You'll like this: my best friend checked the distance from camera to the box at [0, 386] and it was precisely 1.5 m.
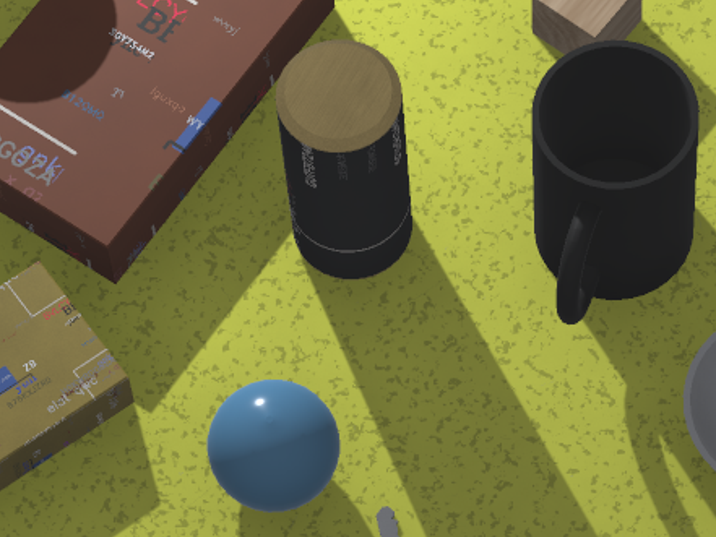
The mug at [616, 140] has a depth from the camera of 1.5 m.
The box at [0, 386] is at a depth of 1.5 m.
